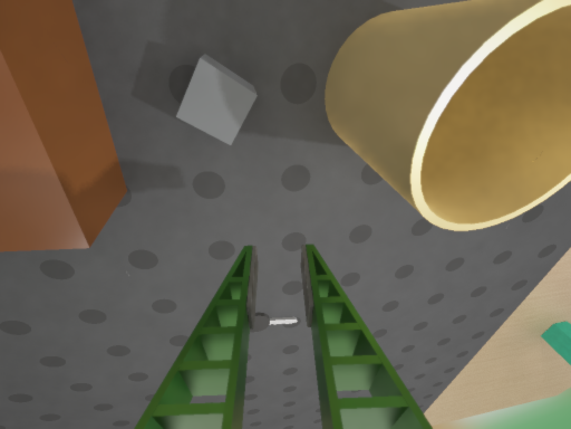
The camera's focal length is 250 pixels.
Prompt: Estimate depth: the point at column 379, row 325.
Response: About 30.3 cm

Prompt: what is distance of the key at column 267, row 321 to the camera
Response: About 25 cm

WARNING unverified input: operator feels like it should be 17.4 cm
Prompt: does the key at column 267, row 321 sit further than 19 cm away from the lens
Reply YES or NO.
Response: YES

